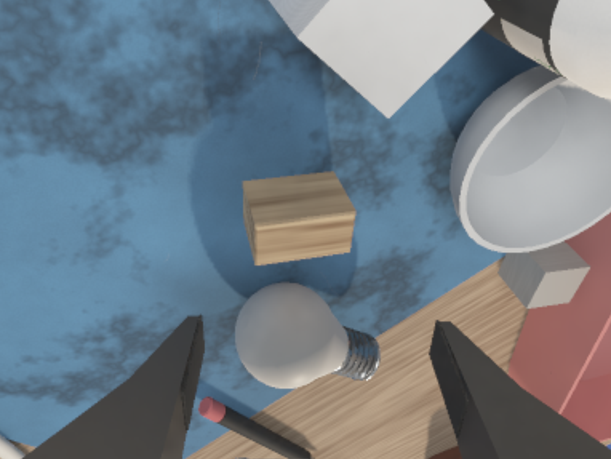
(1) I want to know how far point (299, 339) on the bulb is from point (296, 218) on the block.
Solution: 6.2 centimetres
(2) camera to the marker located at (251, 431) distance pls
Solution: 33.2 centimetres
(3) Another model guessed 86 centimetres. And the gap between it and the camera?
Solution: 33.2 centimetres
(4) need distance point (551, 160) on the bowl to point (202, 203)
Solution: 17.2 centimetres
